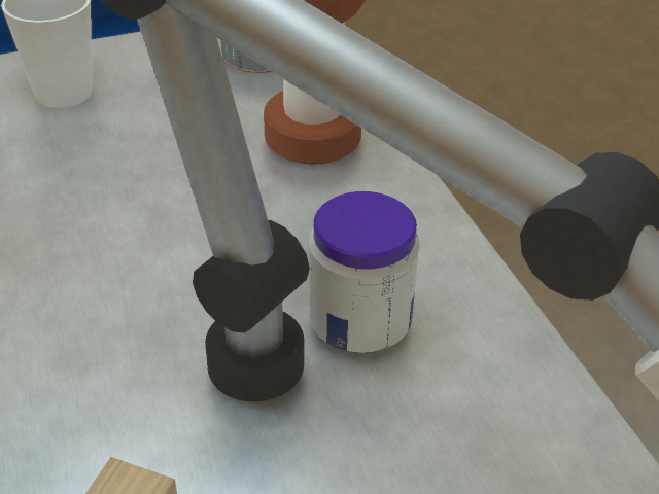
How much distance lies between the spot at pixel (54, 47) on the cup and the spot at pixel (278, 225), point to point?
approximately 40.8cm
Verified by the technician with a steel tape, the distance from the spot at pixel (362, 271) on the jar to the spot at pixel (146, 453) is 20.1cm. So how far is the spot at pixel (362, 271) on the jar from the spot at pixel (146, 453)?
20.1cm
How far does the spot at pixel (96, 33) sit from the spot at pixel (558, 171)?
approximately 189.5cm
